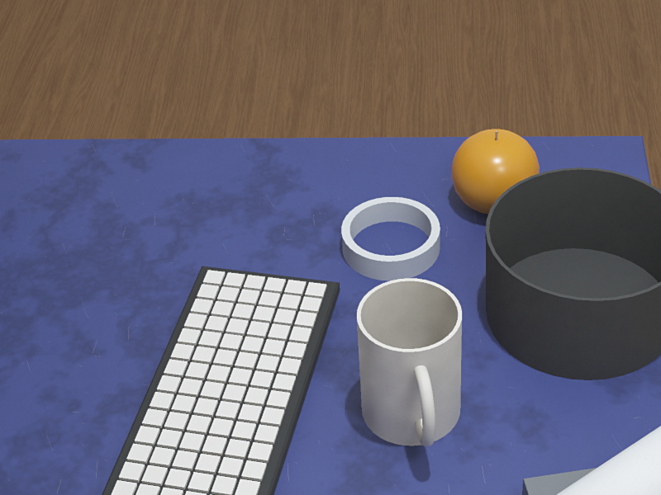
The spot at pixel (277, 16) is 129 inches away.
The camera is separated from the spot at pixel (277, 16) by 129 inches.
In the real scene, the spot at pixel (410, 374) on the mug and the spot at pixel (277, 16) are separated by 88 inches, point to point.
